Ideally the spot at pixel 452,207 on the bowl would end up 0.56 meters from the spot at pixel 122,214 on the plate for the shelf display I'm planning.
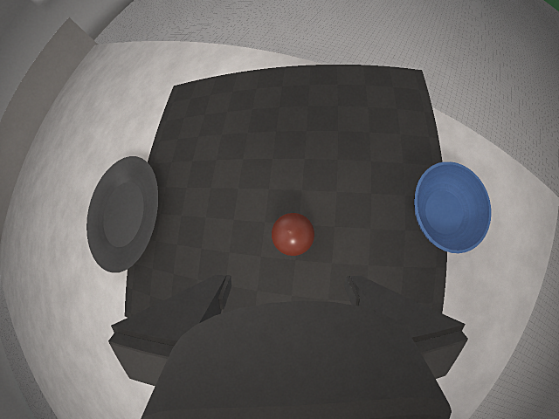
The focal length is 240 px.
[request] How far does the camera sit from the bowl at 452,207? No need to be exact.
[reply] 0.22 meters
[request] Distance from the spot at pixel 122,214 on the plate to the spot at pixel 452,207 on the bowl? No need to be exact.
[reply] 0.45 meters
